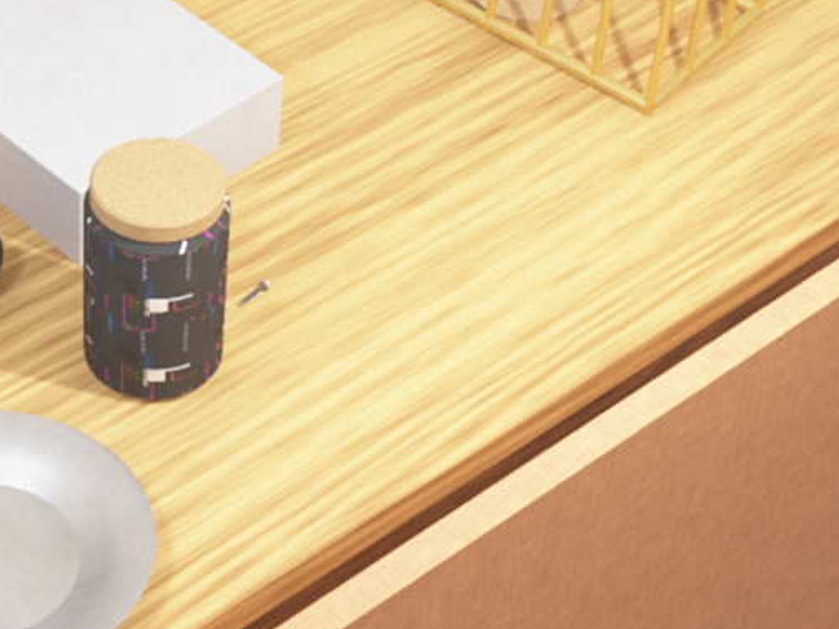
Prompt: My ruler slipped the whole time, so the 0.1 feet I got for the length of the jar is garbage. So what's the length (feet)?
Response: 0.5

